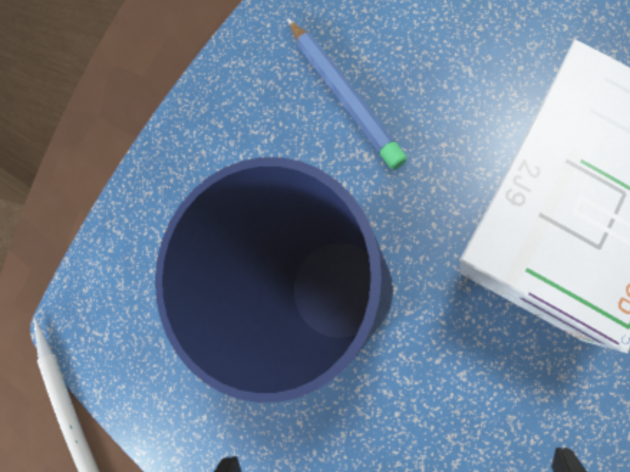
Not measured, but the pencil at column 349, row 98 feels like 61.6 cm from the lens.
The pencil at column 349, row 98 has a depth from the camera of 26 cm.
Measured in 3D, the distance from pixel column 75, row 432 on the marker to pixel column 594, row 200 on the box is 31.1 cm.
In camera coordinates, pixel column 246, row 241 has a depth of 20.7 cm.
